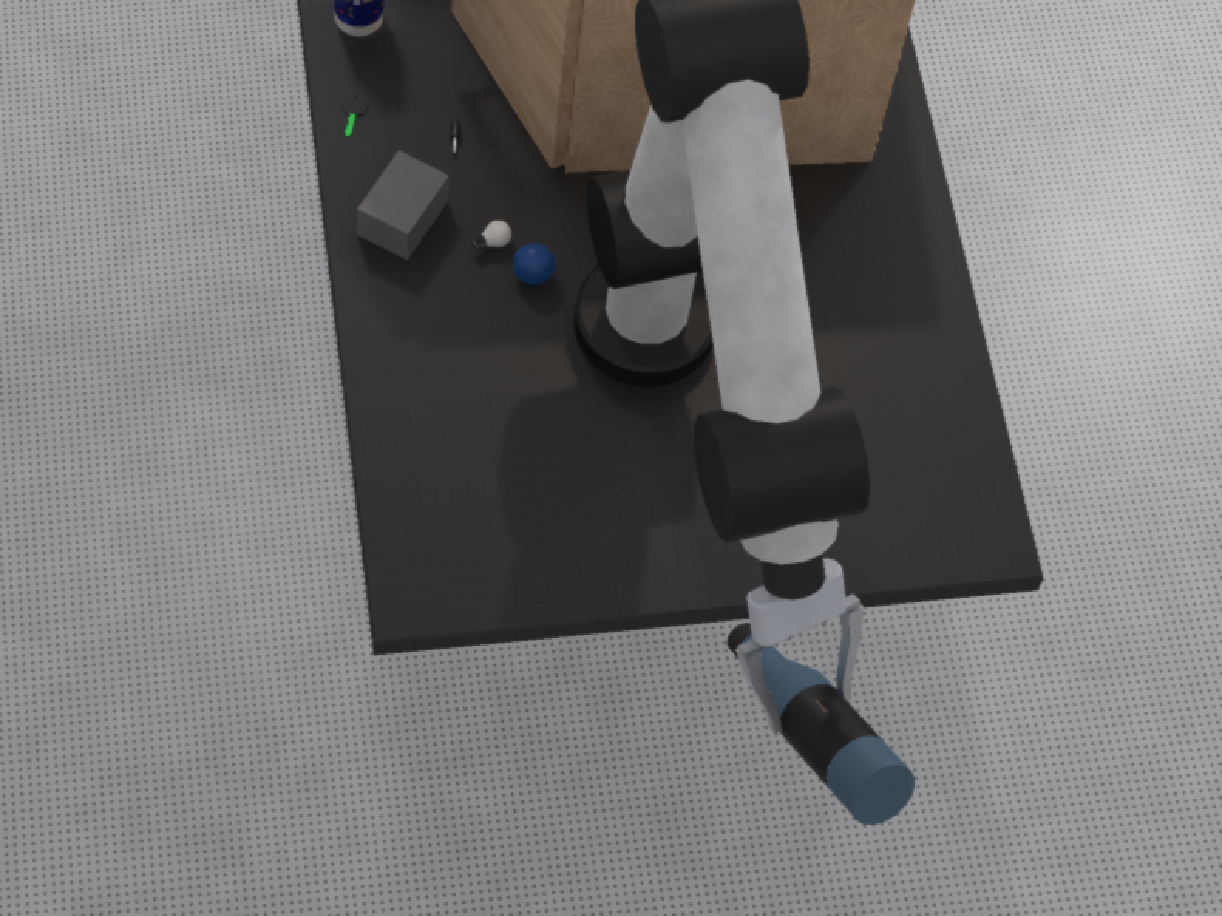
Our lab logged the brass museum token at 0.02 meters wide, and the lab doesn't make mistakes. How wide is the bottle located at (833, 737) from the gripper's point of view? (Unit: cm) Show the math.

Distance ≈ 248.0 cm
Edge pixels: (802, 756), (853, 709)
Size in pixels = √((853 − 802)² + (756 − 709)²) = 69 px
Focal length ≈ 3010 px
Real size = distance × size in pixels ÷ focal length = 248.0 × 69 ÷ 3010 = 5.7 cm
